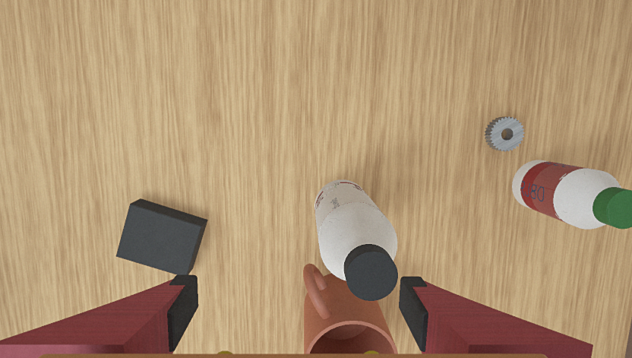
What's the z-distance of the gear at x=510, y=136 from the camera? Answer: roughly 36.2cm
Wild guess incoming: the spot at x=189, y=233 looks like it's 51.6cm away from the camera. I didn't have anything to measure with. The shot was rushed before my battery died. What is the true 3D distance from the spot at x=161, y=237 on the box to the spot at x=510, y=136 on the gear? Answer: roughly 35.5cm
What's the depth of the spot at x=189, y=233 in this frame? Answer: roughly 35.1cm
